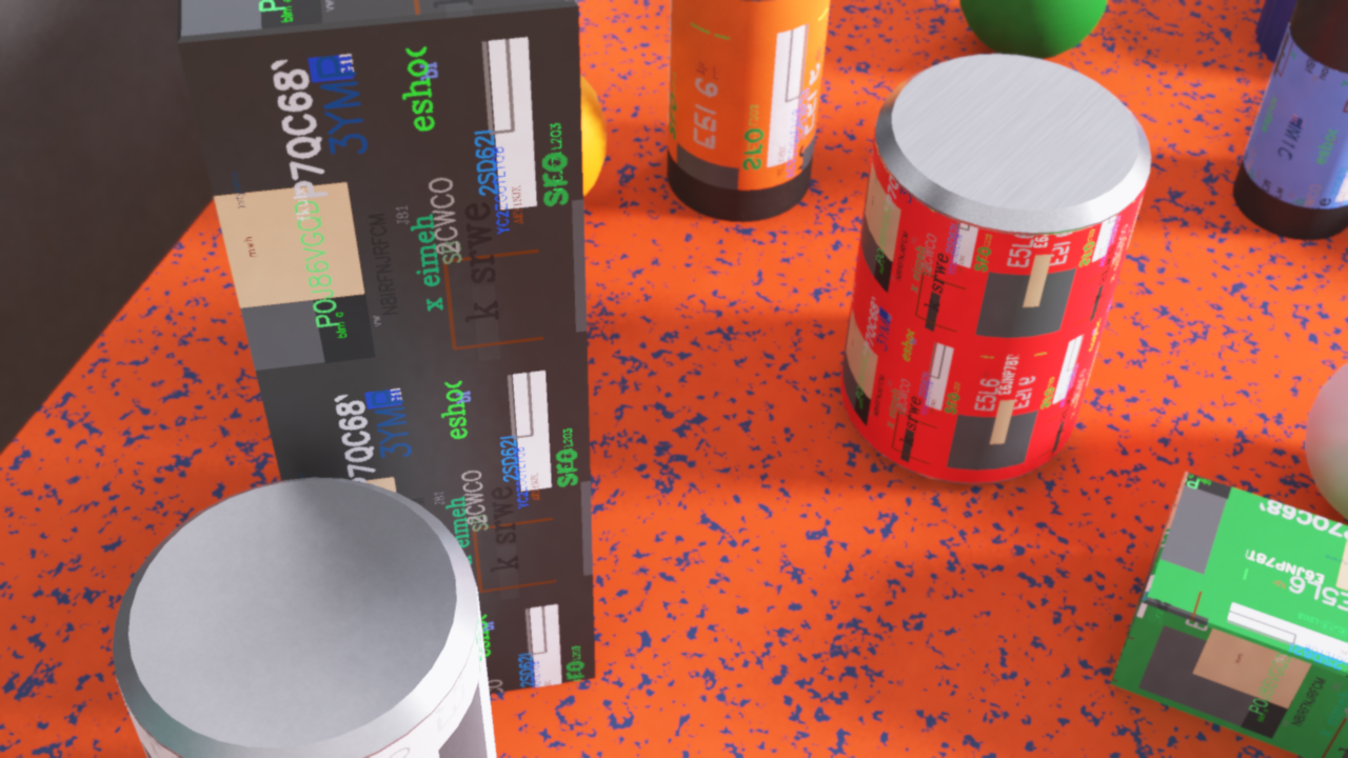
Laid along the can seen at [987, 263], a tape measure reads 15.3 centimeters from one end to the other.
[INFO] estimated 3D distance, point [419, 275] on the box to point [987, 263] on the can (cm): 20.3
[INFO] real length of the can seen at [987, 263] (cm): 15.3
